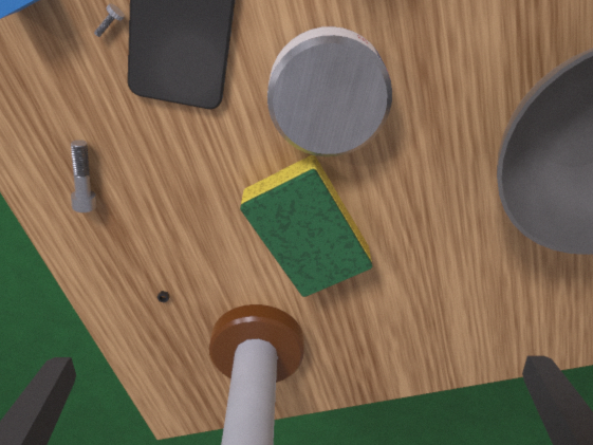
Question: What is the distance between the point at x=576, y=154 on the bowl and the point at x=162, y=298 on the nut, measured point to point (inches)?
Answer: 14.6 inches

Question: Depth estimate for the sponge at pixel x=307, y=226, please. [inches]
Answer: 16.3 inches

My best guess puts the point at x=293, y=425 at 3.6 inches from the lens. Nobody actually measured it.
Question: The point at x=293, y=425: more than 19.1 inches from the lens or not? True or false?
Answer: true

